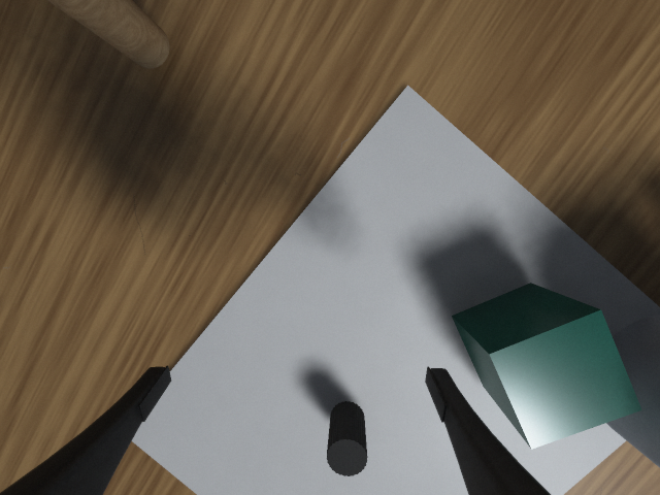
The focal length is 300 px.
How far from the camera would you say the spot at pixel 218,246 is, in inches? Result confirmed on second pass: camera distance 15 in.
15 in
